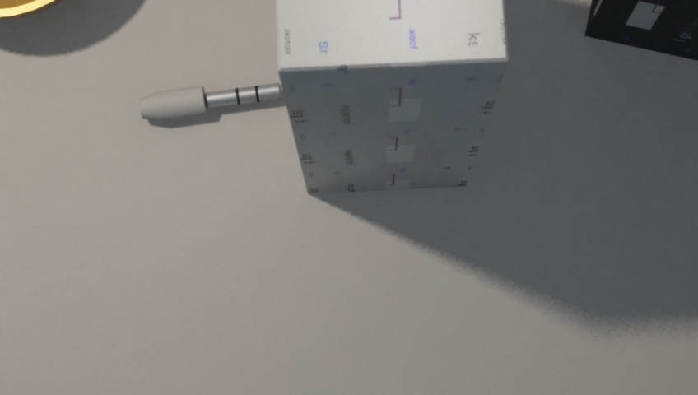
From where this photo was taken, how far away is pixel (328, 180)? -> 49.2 cm.
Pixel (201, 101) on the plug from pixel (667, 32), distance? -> 17.9 cm.
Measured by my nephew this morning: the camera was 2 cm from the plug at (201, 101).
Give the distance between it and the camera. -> Roughly 51.1 cm. The 2 cm figure must have the wrong number or unit.
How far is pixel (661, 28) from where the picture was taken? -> 49.7 cm.
